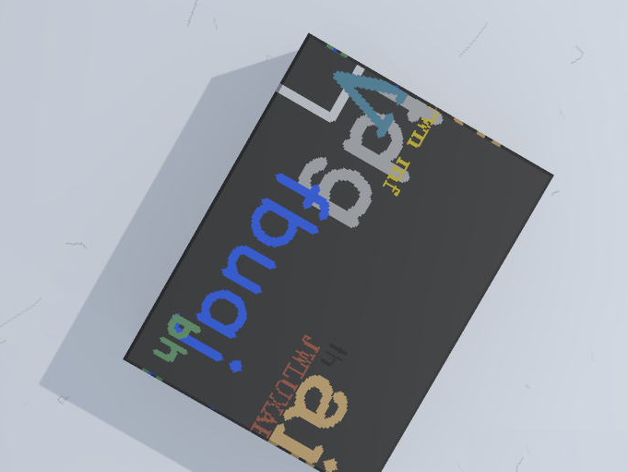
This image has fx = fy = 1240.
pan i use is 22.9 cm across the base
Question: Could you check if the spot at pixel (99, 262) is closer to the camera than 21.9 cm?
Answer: no

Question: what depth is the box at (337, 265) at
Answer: 27.3 cm

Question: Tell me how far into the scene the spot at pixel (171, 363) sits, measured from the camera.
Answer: 27.4 cm

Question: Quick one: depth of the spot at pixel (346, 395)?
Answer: 27.4 cm

